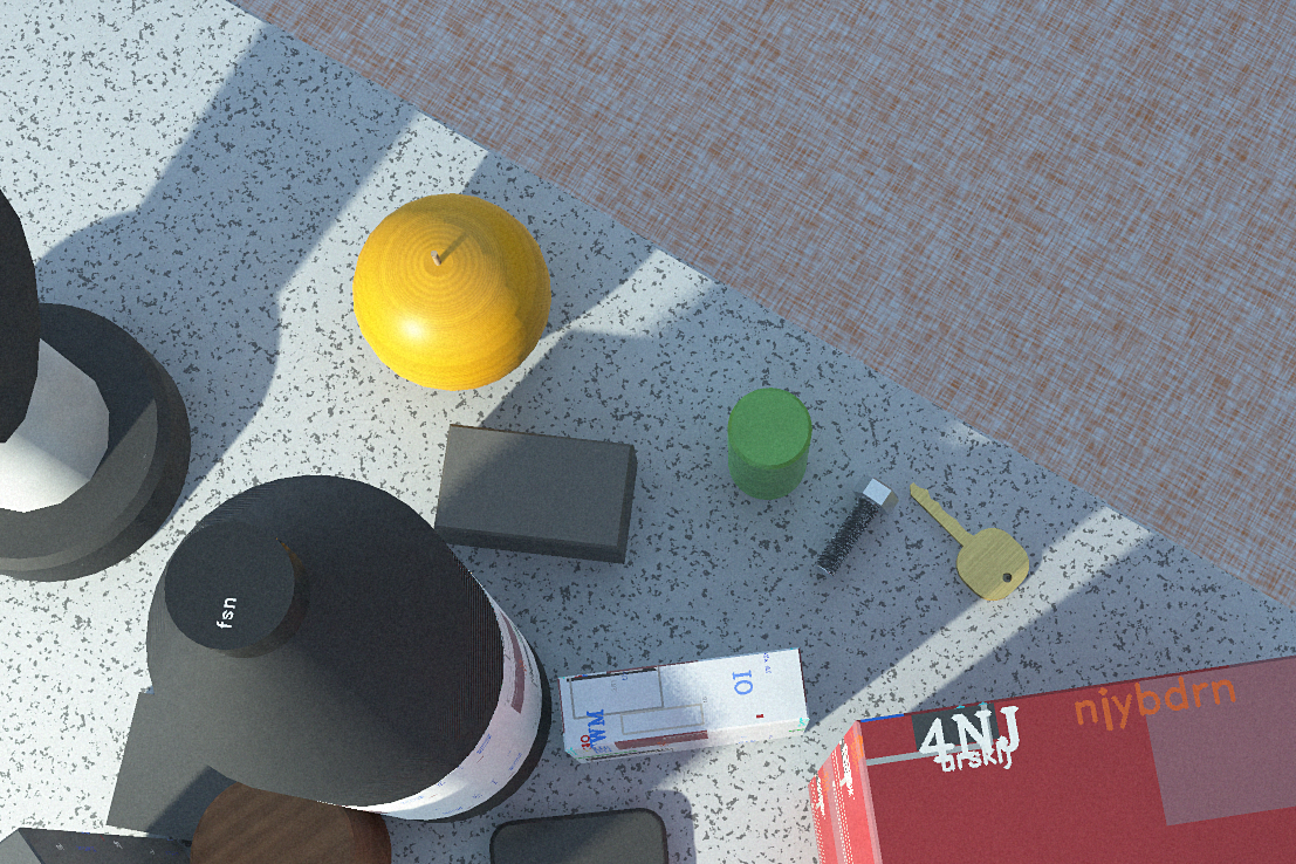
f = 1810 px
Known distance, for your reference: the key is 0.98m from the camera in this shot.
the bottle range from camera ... 0.605m
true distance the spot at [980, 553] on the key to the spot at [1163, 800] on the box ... 0.41m
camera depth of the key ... 0.98m
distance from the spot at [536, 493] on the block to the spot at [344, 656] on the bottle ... 0.344m
